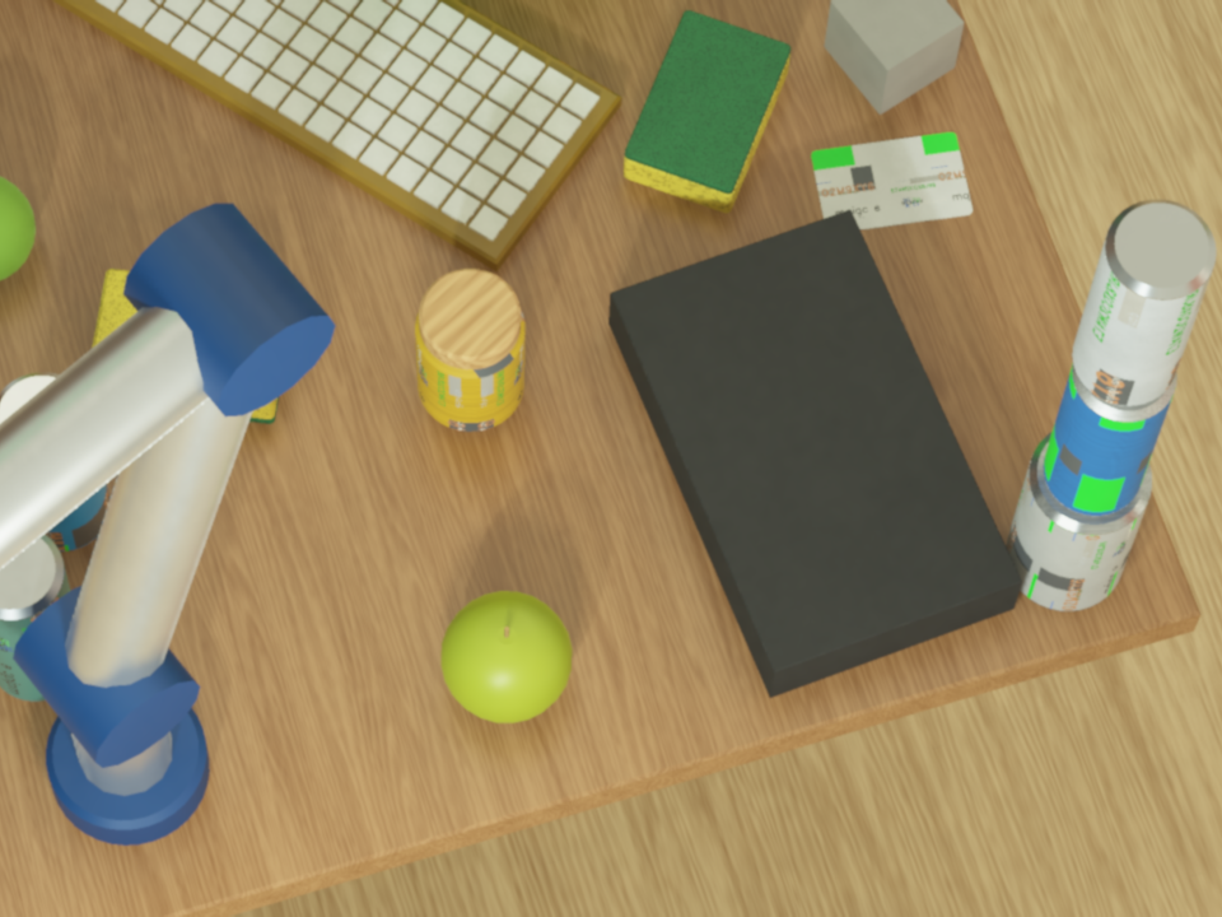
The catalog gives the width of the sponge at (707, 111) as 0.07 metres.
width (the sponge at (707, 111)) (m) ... 0.07
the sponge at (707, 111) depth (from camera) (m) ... 2.52
